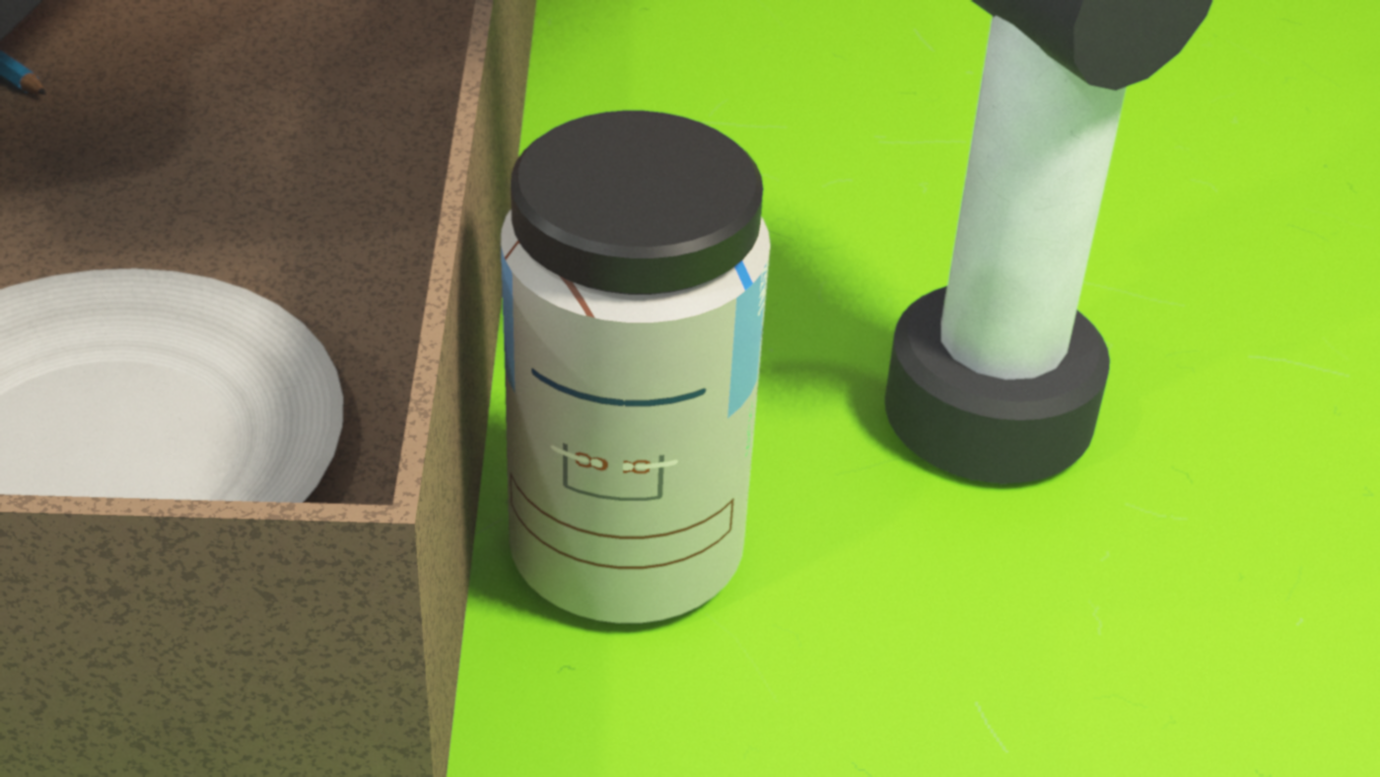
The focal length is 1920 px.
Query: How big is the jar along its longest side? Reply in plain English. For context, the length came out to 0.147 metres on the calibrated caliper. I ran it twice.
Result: I'll go with the given 0.147 metres.
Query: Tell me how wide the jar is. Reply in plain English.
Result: 0.068 metres wide.
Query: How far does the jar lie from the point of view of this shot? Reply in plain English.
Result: 0.489 metres.
